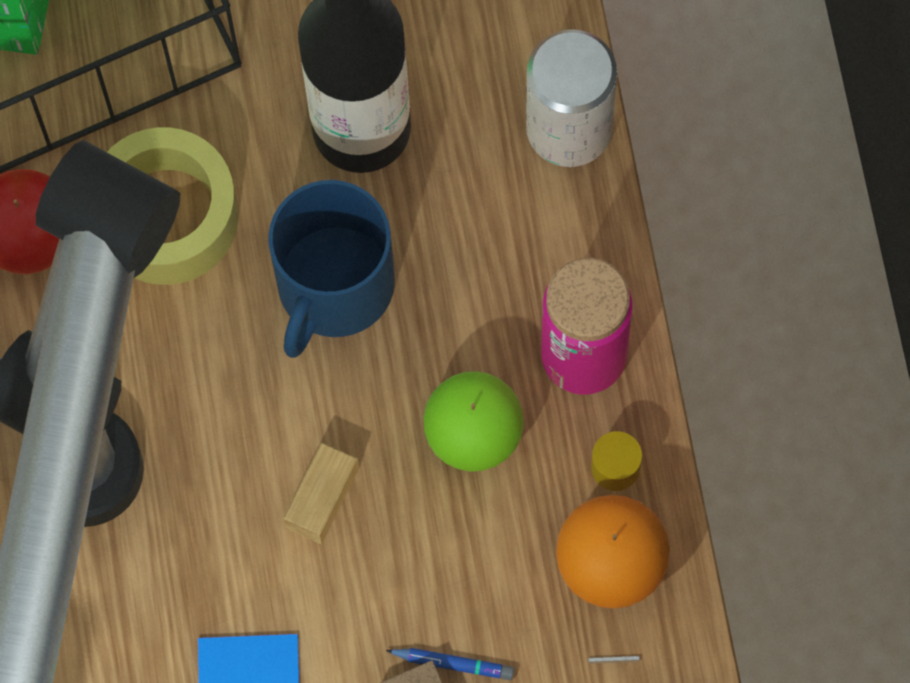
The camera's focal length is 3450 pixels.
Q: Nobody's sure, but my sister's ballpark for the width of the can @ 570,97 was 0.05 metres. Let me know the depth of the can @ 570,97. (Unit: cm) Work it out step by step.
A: Physical span ≈ 6.5 cm
Endpoints: (527, 96), (614, 99)
Apparent span = √((614 − 527)² + (99 − 96)²) = 87 px
Depth = focal length × physical span ÷ apparent span = 3450 × 6.5 ÷ 87 = 257.8 cm
